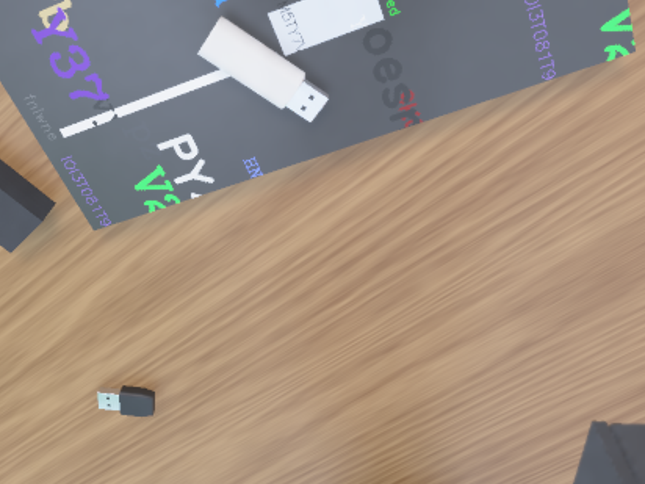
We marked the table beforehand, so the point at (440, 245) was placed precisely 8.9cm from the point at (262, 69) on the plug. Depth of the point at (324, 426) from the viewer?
The range from the camera to the point at (324, 426) is 27.7cm.

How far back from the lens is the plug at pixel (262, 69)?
The plug at pixel (262, 69) sits 17.7cm from the camera.

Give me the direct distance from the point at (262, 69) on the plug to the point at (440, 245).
Measured in 3D, the distance from the point at (262, 69) on the plug to the point at (440, 245) is 8.9cm.

